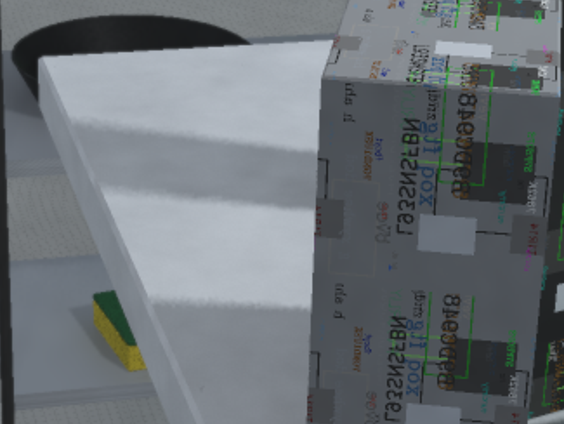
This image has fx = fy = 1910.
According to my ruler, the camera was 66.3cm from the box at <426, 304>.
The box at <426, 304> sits 66.3cm from the camera.
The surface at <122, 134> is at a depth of 118.6cm.
